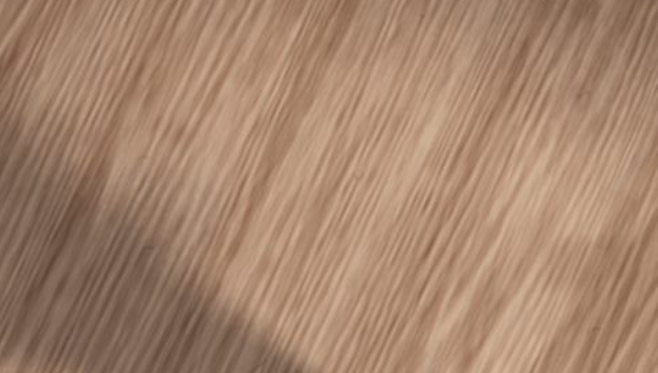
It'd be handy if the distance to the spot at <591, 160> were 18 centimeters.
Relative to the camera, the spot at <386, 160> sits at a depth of 18.5 centimeters.
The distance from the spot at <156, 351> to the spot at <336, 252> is 6 centimeters.
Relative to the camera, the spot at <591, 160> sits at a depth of 17.9 centimeters.
